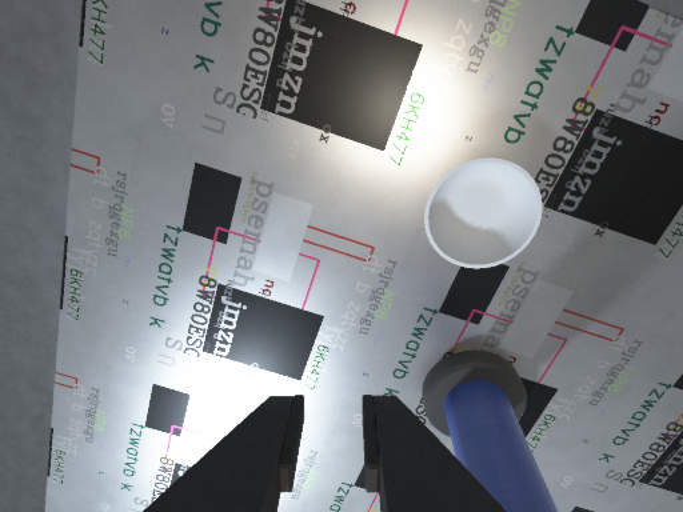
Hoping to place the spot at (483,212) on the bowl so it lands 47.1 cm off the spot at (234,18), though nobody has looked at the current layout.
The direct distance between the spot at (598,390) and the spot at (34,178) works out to 138.1 cm.
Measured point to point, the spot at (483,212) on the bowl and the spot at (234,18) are 22.5 cm apart.
